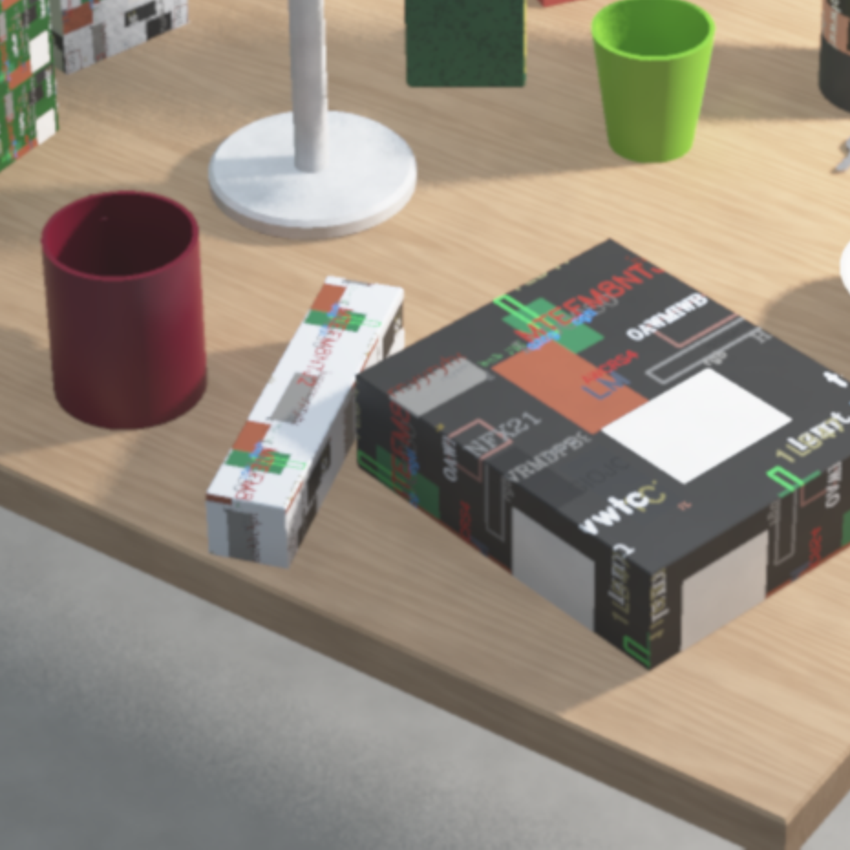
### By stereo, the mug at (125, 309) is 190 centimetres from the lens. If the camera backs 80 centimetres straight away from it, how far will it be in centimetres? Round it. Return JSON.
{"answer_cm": 270}

